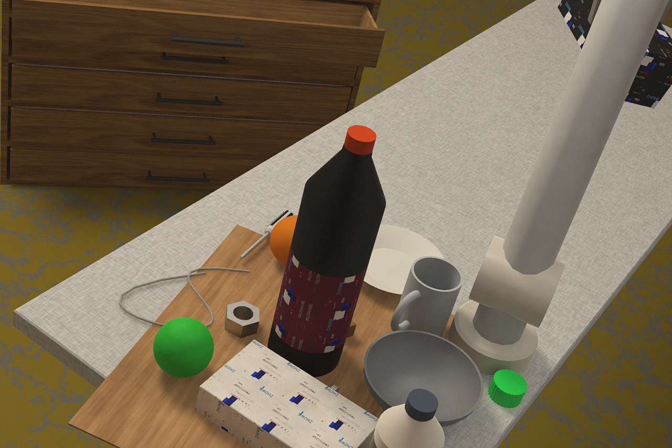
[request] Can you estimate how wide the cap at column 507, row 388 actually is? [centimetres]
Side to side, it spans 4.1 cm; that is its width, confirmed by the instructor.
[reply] 4.1
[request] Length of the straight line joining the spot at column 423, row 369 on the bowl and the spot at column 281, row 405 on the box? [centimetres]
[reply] 21.4
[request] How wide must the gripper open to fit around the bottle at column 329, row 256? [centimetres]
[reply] 8.7
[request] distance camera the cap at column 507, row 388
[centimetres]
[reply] 120.1
